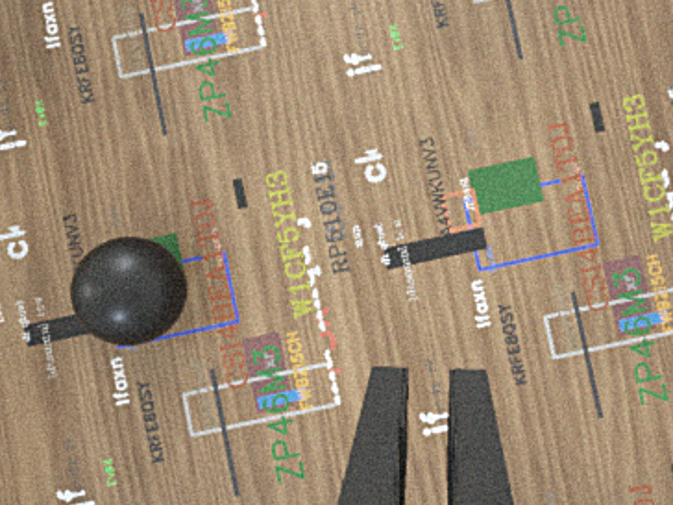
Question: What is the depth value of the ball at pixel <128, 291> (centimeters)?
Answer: 27.9 cm from the camera.

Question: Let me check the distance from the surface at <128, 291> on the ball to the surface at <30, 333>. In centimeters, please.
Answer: Around 7.3 cm, point to point.

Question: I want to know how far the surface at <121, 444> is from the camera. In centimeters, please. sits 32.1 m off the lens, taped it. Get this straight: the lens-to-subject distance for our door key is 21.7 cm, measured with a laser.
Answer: Roughly 32.1 cm. The 32.1 m figure must have the wrong number or unit.

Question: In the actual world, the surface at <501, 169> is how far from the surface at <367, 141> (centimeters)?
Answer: I'd say 5.8 cm.

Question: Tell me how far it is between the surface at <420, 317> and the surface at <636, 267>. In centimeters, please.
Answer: About 9.3 cm, straight-line.

